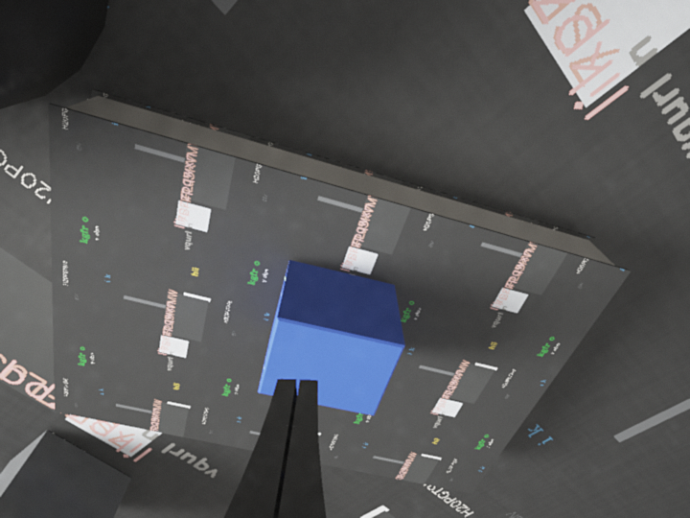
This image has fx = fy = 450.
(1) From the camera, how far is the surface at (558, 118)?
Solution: 6 inches.
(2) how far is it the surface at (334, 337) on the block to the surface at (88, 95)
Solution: 5 inches.
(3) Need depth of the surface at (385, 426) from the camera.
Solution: 7 inches.
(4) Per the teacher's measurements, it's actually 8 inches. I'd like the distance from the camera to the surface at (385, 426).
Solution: 8 inches.
